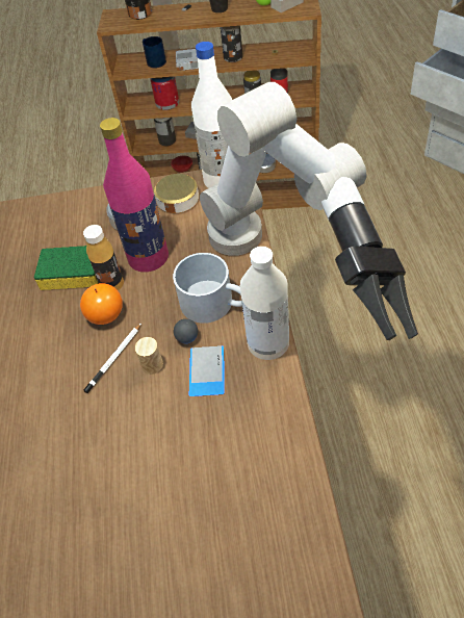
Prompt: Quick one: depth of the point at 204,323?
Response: ~1.034m

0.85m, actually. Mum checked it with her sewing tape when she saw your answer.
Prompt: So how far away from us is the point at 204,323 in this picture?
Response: 0.85m

